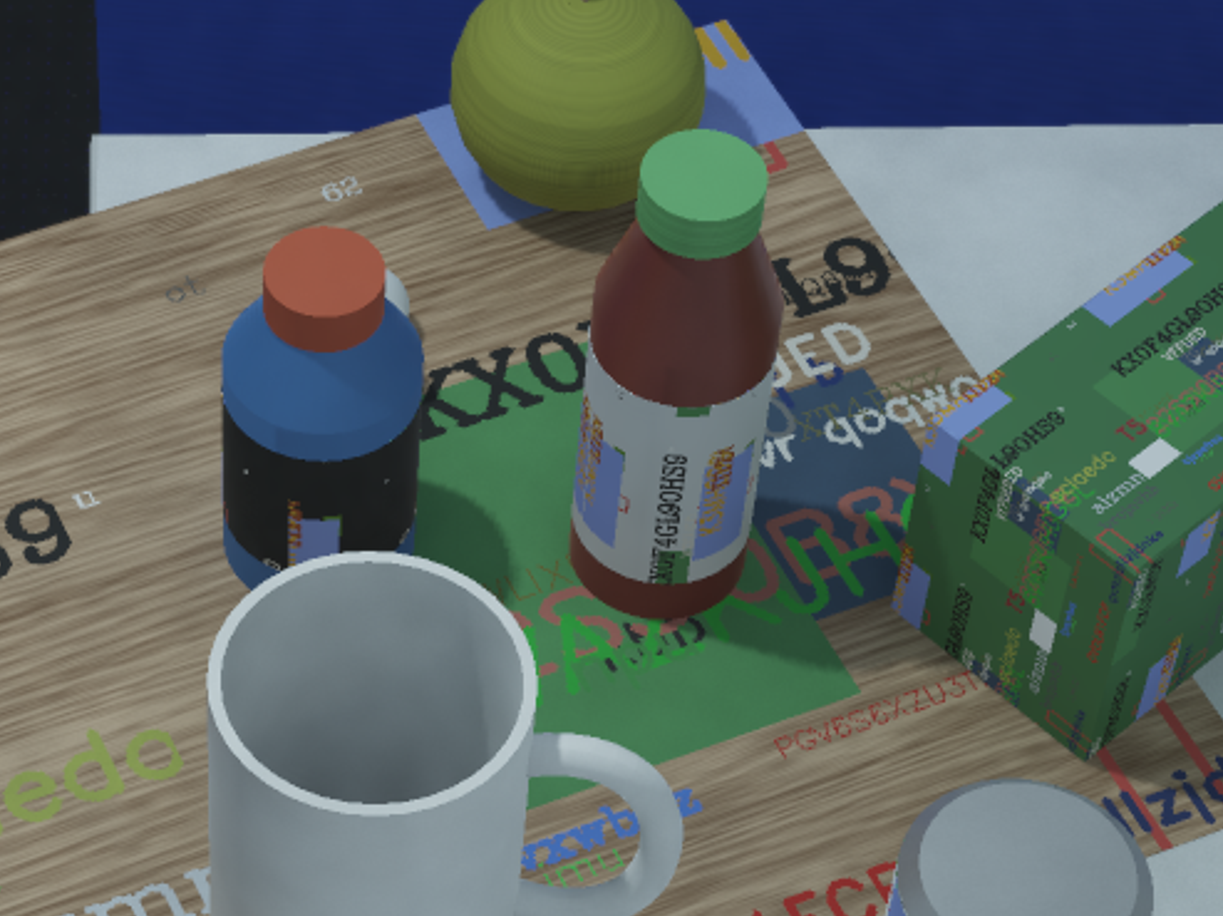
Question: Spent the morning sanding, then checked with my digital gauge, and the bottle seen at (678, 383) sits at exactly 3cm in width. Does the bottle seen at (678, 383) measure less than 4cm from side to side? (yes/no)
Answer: Yes.

